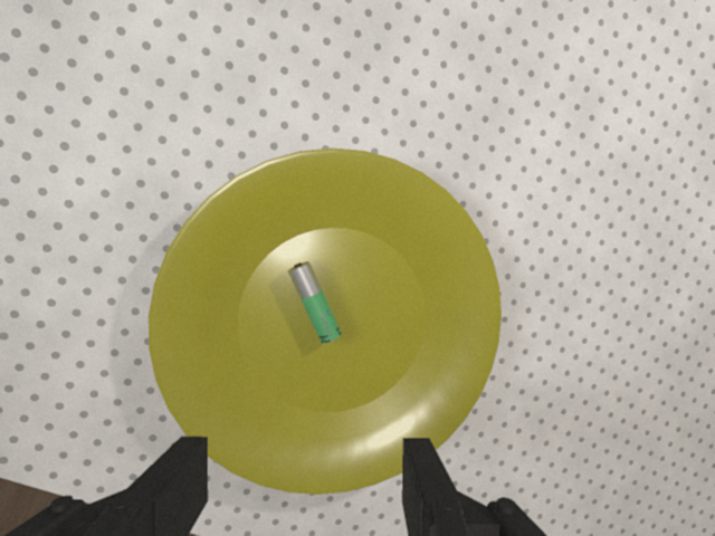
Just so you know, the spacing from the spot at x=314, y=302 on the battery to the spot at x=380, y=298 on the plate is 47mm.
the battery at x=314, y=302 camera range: 242mm
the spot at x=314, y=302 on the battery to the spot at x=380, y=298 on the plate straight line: 47mm
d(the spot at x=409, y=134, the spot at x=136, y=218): 172mm
